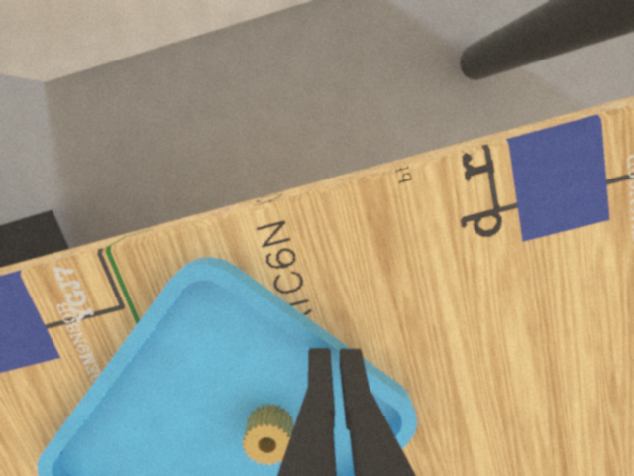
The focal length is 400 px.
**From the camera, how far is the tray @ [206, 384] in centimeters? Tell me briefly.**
Along the camera's viewing axis, the tray @ [206, 384] is 18.5 cm out.

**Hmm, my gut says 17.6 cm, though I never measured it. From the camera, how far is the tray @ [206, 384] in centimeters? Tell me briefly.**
The tray @ [206, 384] sits 18.5 cm from the camera.

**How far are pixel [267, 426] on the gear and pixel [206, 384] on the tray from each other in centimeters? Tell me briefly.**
The distance from pixel [267, 426] on the gear to pixel [206, 384] on the tray is 3.5 cm.

